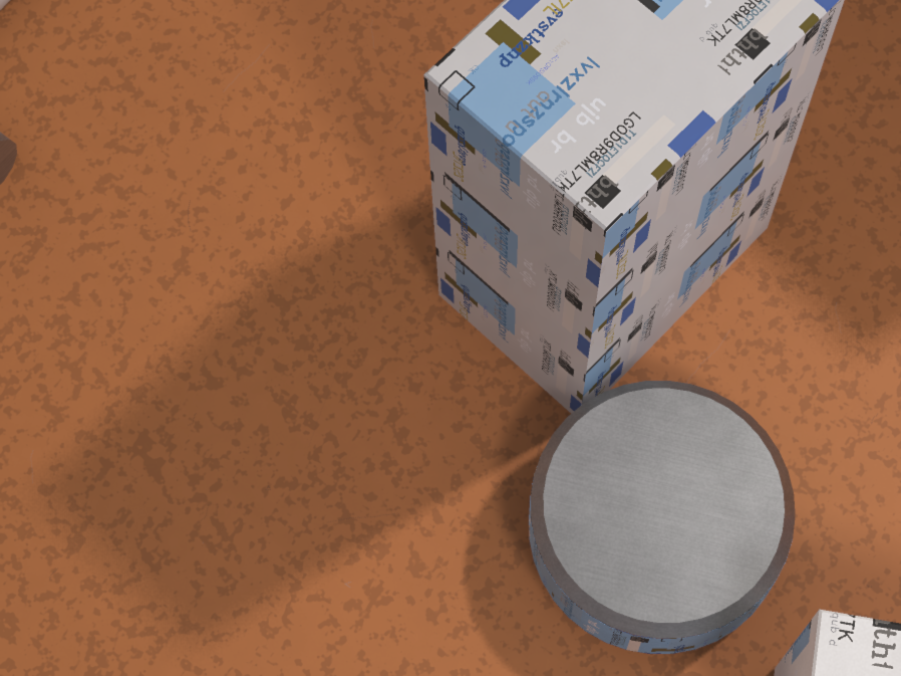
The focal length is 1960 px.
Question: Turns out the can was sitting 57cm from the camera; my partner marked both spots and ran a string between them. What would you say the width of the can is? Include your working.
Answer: Depth ≈ 57.0 cm (as stated)
Edge pixels: (529, 517), (795, 517)
Size in pixels = 795 − 529 = 266 px
Real size = depth × size in pixels ÷ focal length = 57.0 × 266 ÷ 1960 = 7.7 cm
